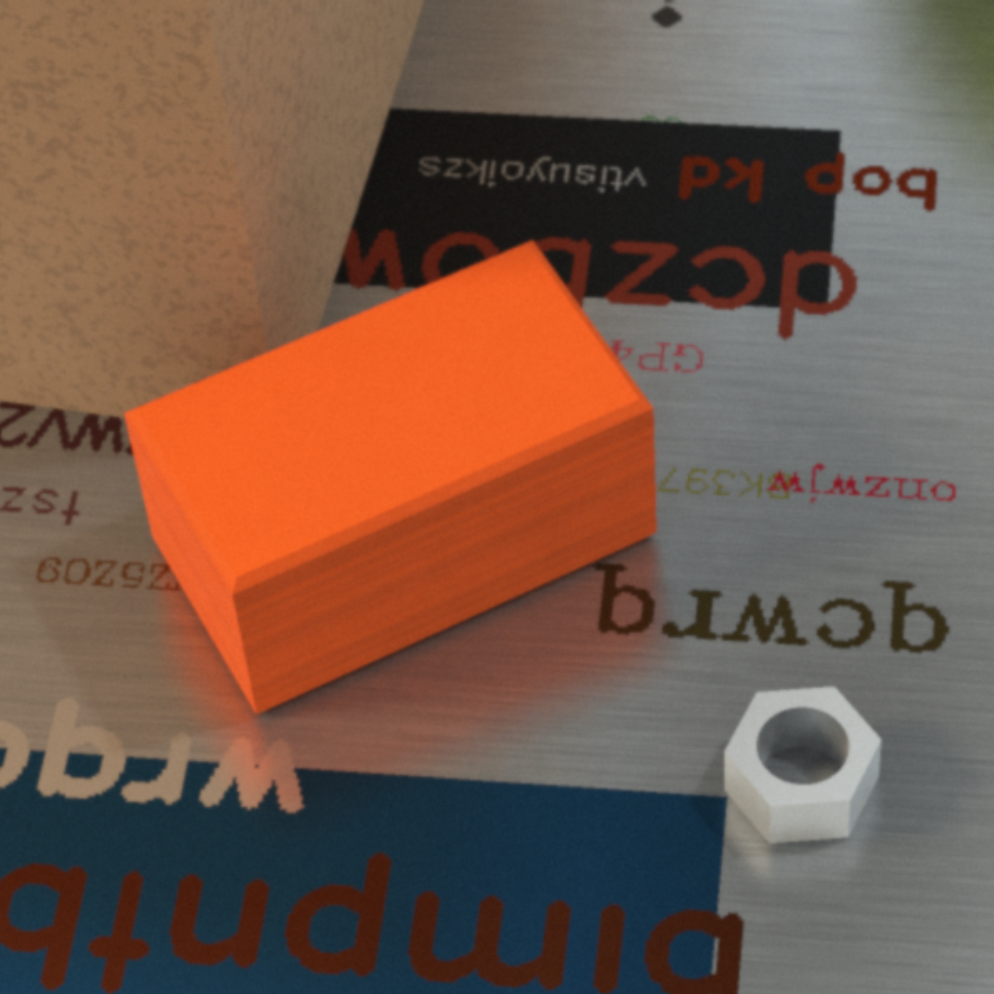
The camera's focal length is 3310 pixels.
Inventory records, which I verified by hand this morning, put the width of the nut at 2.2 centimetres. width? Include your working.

True size: about 2.2 cm (given)
No estimate is needed, so the answer is 2.2 cm.
